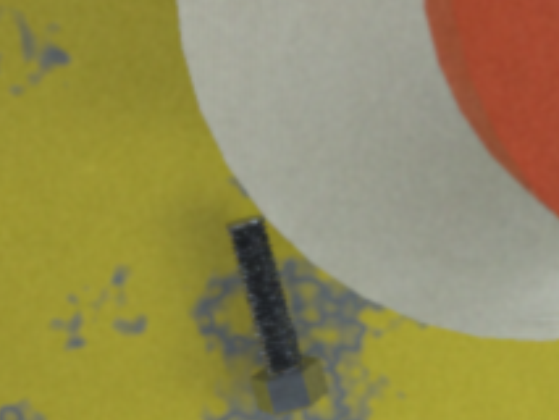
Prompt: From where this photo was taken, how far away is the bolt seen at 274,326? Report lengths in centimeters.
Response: It's about 24 centimetres away.

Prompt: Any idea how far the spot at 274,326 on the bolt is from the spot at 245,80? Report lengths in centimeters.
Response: About 14.9 centimetres apart.

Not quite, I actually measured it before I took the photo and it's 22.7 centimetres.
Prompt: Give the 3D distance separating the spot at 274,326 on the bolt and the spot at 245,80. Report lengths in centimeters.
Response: It's 22.7 centimetres.

